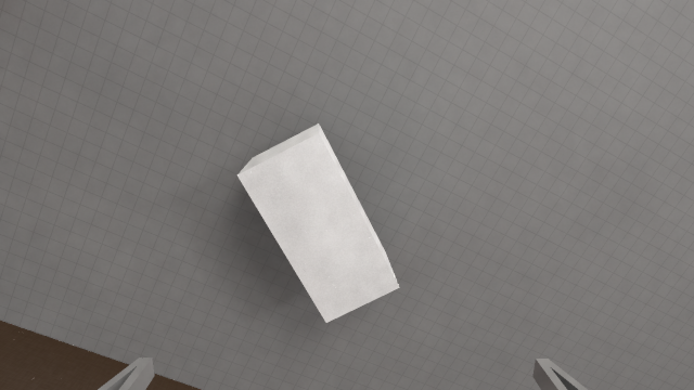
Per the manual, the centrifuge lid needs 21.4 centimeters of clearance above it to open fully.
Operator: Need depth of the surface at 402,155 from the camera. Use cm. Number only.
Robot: 26.6
